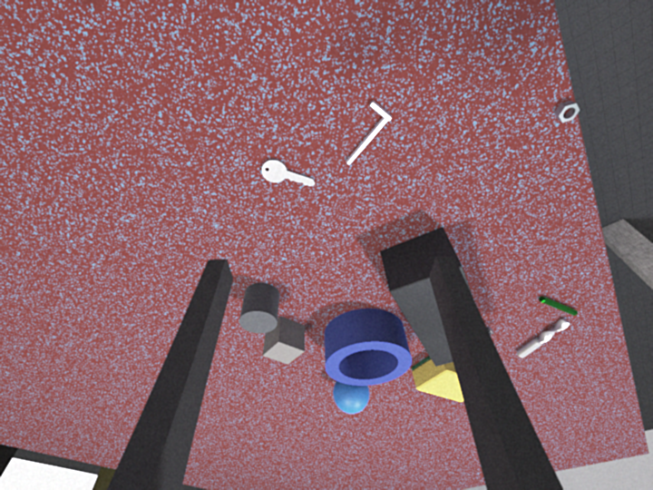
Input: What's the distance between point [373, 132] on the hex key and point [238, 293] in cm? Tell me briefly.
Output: That's roughly 24 cm.
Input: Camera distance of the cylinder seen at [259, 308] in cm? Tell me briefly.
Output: Around 34.6 cm.
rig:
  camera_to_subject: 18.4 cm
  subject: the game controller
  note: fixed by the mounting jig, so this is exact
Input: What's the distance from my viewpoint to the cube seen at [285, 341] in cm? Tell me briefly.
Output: It's roughly 39.3 cm from the lens.
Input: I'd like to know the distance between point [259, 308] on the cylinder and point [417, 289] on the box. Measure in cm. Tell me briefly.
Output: Just about 16.4 cm.
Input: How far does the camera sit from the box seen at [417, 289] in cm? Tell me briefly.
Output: I'd say 30.3 cm.
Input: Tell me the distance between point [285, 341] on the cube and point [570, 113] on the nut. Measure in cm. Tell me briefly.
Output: Roughly 35.4 cm in a straight line.
